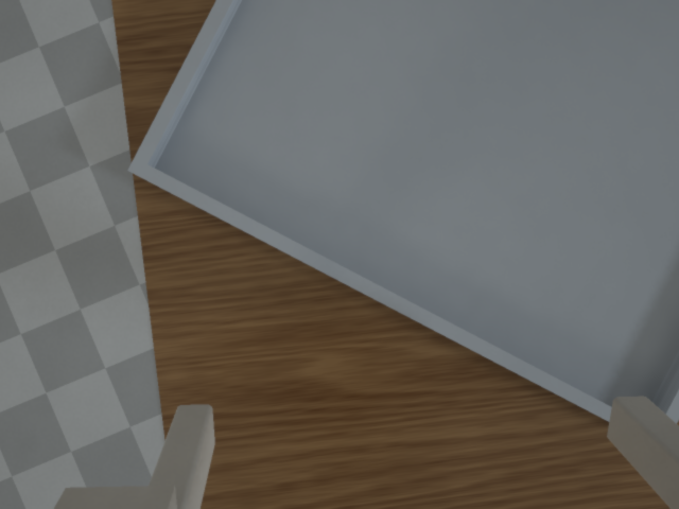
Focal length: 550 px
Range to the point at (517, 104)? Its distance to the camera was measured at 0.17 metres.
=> 0.17 metres
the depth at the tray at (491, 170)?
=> 0.17 metres
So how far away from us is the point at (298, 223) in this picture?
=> 0.165 metres
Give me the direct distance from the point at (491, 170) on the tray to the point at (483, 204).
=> 0.011 metres
